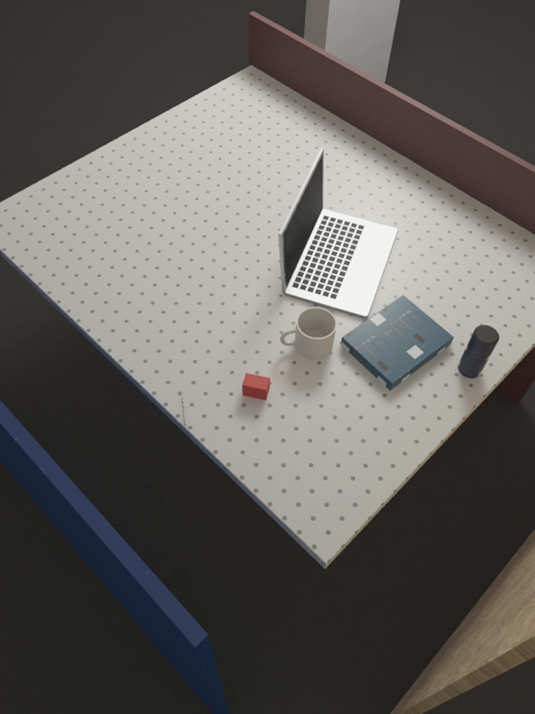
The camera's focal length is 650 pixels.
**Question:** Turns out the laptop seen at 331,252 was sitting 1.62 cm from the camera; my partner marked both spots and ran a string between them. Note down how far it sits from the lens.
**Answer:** 1.62 cm can't be right. It looks like about 1.62 m.

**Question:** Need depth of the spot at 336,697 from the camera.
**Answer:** approx. 1.64 m

